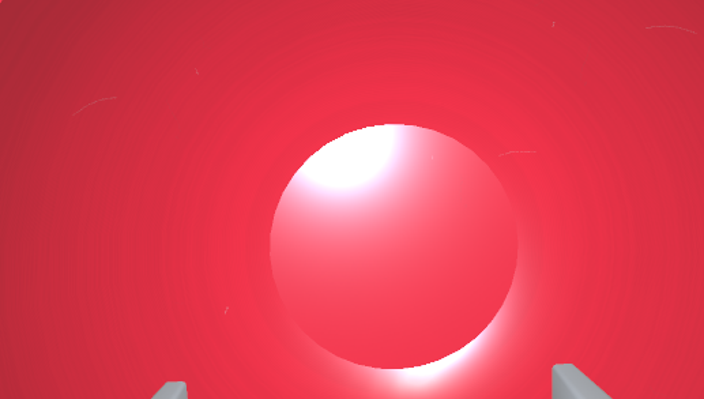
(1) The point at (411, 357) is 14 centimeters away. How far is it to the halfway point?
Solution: 7 centimeters
